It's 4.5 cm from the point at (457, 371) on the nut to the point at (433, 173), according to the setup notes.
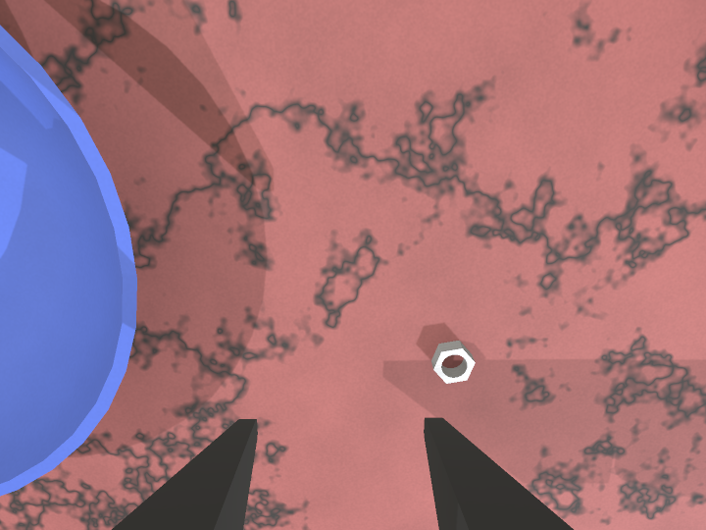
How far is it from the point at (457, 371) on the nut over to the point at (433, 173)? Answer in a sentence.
The distance from the point at (457, 371) on the nut to the point at (433, 173) is 4.5 cm.
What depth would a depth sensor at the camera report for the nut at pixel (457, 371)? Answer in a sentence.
The range from the camera to the nut at pixel (457, 371) is 13.2 cm.
